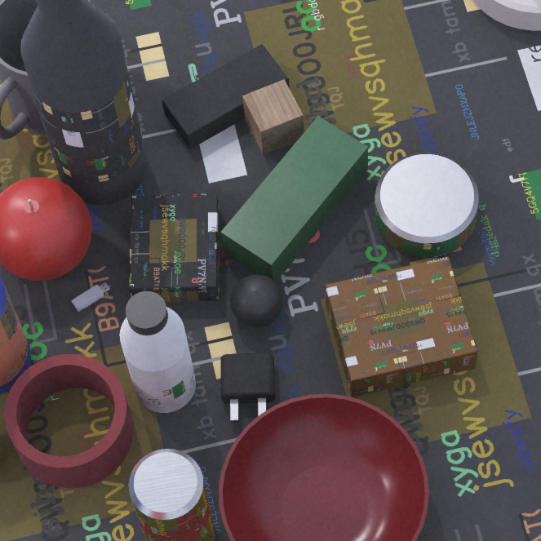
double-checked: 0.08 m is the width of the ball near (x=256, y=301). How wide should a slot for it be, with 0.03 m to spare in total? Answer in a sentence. That comes to 0.11 m.
